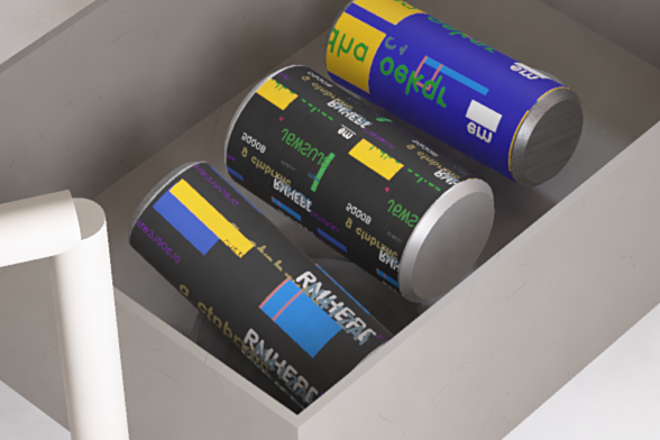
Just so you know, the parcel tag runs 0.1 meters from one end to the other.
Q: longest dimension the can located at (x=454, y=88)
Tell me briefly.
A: It's 0.14 meters long.
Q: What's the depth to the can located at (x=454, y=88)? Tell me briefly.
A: It's 1.52 meters away.
